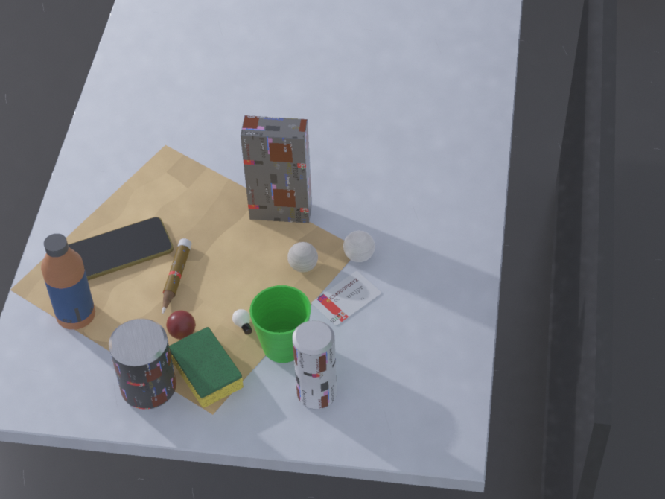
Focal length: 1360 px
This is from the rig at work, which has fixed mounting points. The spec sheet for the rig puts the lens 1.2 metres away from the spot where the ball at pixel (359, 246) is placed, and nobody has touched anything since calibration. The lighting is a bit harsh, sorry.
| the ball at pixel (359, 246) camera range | 1.2 metres. |
